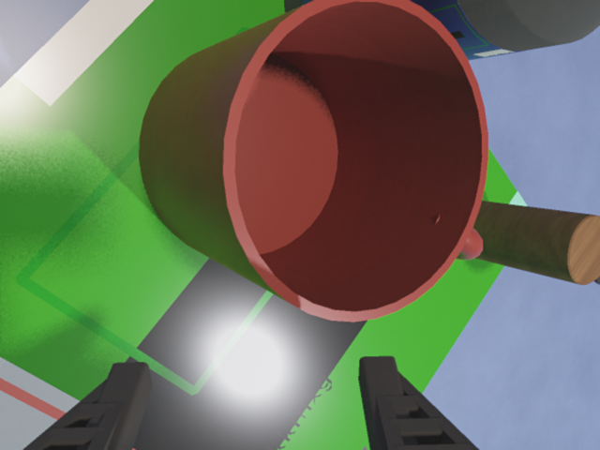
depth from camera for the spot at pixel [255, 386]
235 mm.

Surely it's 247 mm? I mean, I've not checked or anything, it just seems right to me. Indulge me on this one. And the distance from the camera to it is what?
It's about 235 mm away.

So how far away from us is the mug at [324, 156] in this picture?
I'd say 231 mm.

